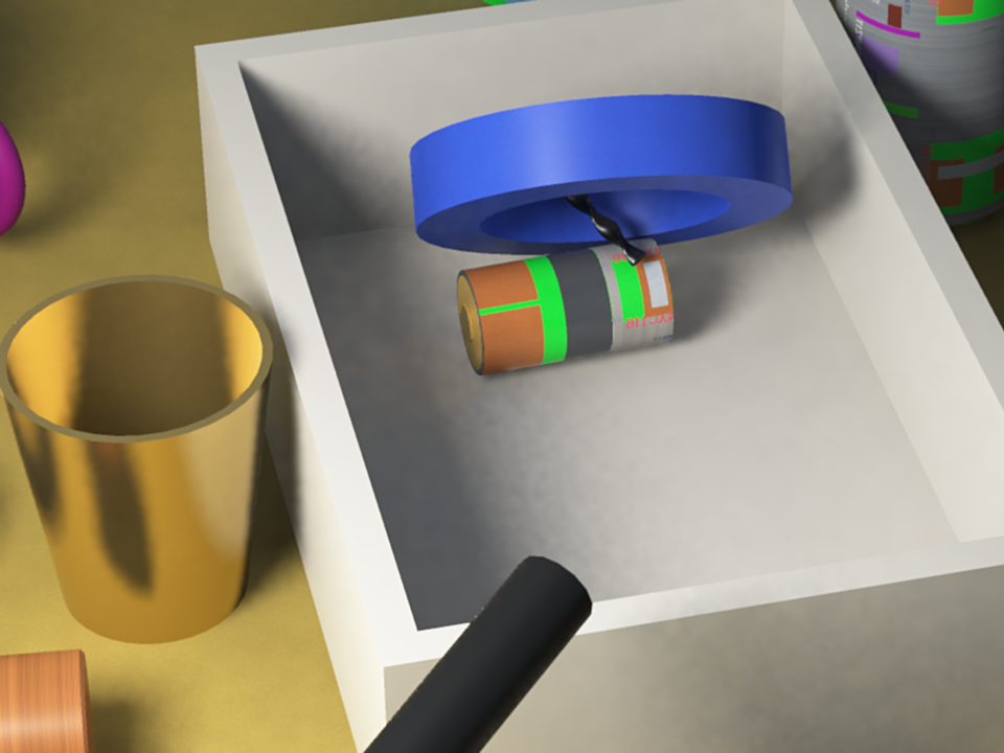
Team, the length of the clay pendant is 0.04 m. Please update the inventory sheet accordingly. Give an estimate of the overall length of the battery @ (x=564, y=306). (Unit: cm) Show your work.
Distance ≈ 128.6 cm
Edges: (460, 324), (669, 287)
Apparent size = sqrt((669 - 460)^2 + (324 - 287)^2) = 212 px
Focal length ≈ 4190 px
Actual size = distance * apparent size / focal length = 128.6 * 212 / 4190 = 6.5 cm
